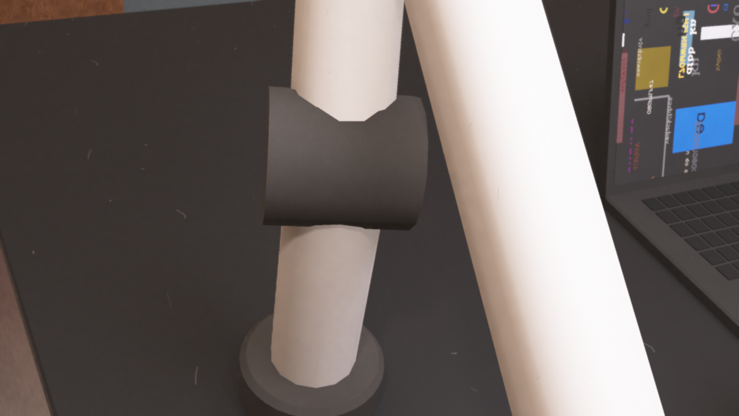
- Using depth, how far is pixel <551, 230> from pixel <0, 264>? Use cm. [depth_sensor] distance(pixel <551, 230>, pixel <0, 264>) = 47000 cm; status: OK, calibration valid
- That 47000 cm doesn't fit this picture. I'd estimate 167.2 cm.
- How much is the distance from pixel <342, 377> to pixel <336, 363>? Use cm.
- Roughly 1.9 cm in a straight line.
